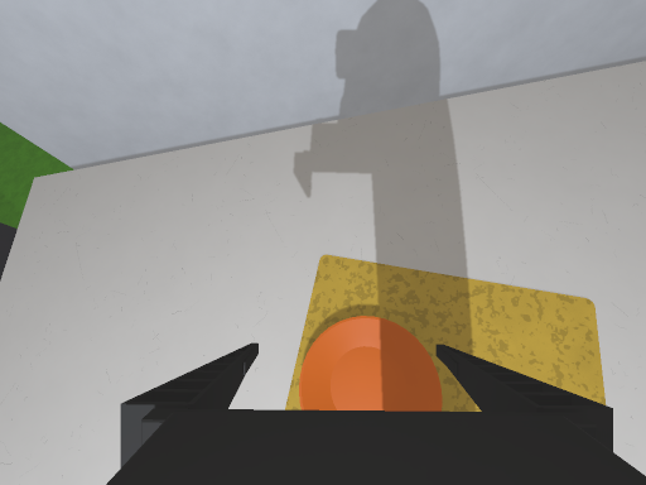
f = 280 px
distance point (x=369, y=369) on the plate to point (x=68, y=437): 0.4m
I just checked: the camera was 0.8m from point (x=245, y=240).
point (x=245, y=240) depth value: 0.8m
